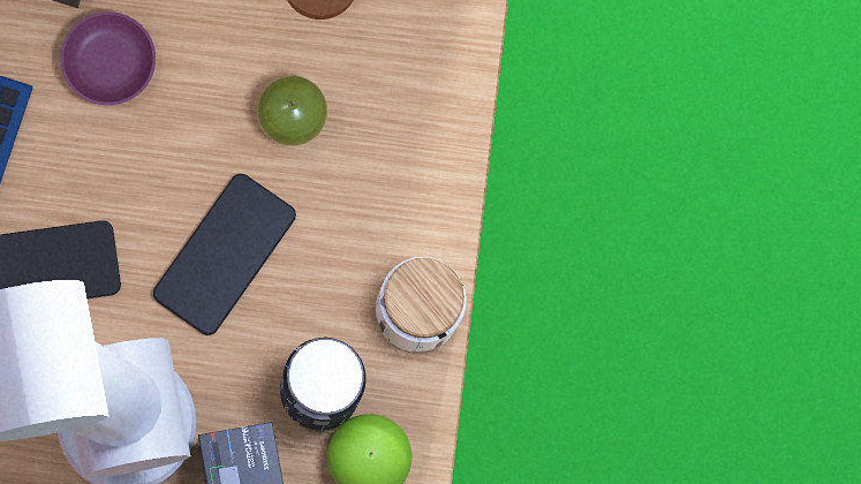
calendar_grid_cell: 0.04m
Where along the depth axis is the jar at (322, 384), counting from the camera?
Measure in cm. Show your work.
Actual size ≈ 7.3 cm
Edge pixels: (286, 365), (359, 402)
Size in pixels = sqrt((359 - 286)^2 + (402 - 365)^2) = 82 px
Focal length ≈ 3840 px
Depth = focal length * actual size / size in pixels = 3840 * 7.3 / 82 = 341.9 cm
